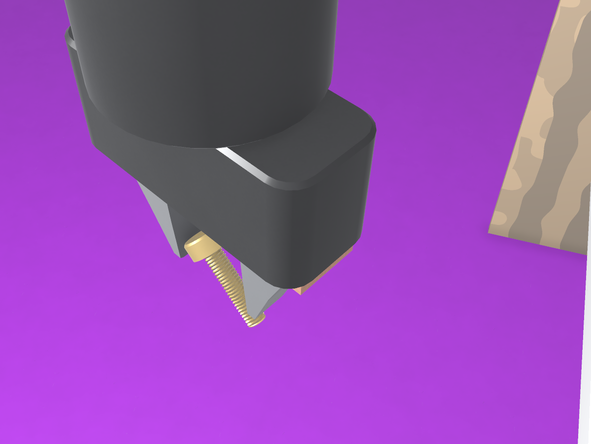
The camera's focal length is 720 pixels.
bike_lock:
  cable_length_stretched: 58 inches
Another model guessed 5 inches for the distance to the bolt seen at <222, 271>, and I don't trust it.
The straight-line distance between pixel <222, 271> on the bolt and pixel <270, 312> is 52 inches.
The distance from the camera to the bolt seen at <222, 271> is 10 inches.
